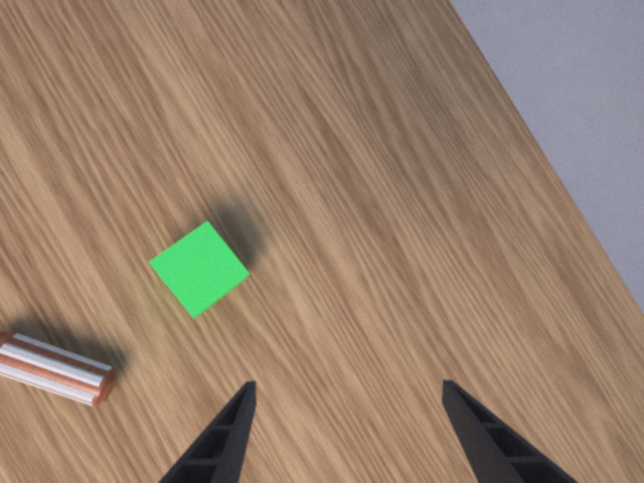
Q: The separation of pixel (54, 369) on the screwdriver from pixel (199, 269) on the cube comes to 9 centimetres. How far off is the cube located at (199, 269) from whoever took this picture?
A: 22.9 centimetres.
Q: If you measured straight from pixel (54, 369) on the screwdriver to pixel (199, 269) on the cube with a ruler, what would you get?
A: 9 centimetres.
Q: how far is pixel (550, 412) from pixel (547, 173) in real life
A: 19.1 centimetres.
